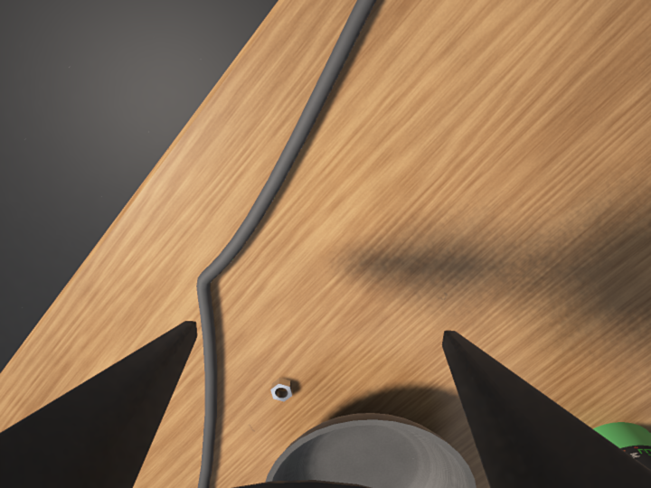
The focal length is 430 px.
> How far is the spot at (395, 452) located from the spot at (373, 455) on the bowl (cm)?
Estimated: 1.1 cm.
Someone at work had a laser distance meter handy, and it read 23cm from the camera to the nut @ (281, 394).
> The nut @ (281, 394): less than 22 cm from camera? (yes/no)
no
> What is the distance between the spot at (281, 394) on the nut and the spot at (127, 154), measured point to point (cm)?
Straight line: 107.2 cm.
